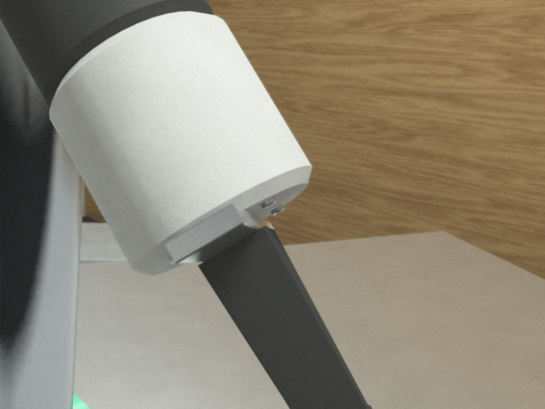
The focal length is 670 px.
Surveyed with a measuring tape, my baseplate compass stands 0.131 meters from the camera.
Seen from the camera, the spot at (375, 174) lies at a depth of 2.773 meters.
